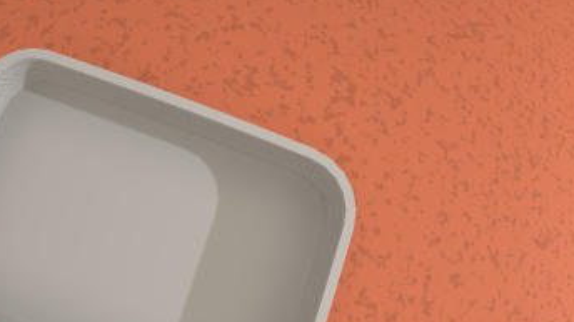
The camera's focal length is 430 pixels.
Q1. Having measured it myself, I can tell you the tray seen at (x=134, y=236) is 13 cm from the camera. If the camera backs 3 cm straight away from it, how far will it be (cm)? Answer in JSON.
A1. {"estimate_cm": 16}

